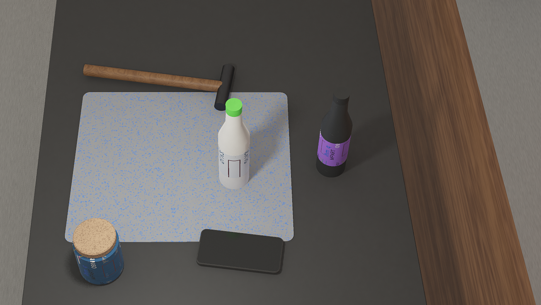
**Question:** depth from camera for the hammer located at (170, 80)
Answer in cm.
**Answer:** 185 centimetres.

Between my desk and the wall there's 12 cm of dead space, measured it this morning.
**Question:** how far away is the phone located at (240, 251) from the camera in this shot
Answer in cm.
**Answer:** 163 centimetres.

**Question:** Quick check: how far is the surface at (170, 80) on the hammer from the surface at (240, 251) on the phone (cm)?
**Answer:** 44 centimetres.

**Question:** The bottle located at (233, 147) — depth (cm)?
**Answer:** 161 centimetres.

